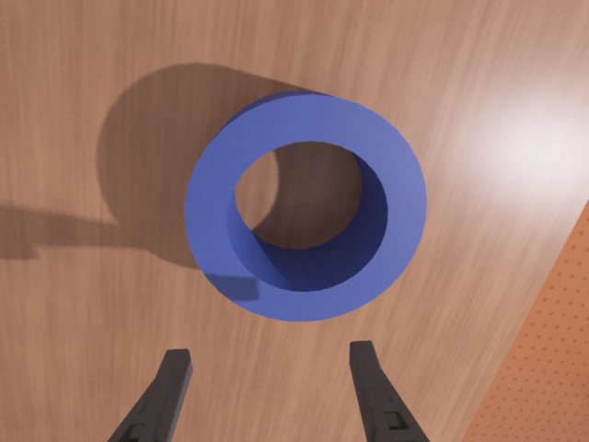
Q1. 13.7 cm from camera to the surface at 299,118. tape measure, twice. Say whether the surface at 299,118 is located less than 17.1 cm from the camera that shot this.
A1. Yes

